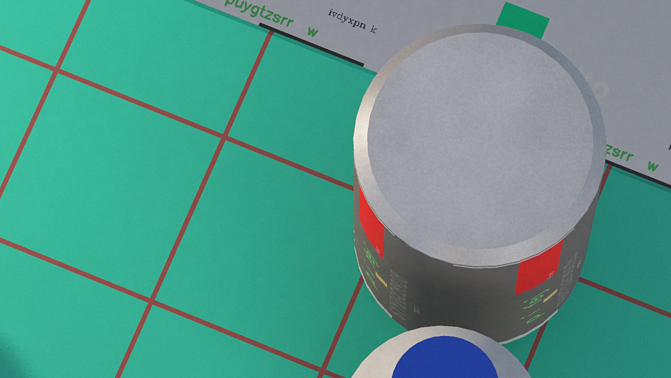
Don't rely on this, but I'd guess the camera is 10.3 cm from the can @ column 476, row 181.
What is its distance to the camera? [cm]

Roughly 110.3 cm

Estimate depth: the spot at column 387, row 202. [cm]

Roughly 110.1 cm

